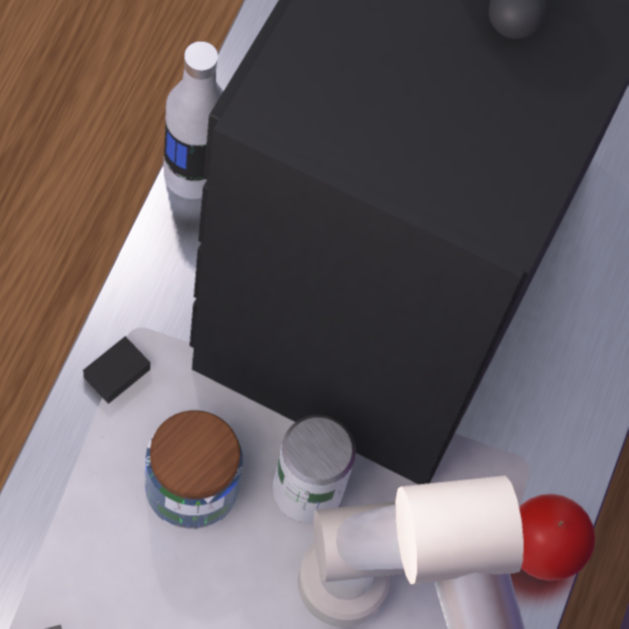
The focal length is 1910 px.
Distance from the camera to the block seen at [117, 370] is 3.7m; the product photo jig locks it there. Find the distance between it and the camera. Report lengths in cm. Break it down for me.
Depth = 370.0 cm (your figure)
There's nothing to calculate: the depth is 370.0 cm.
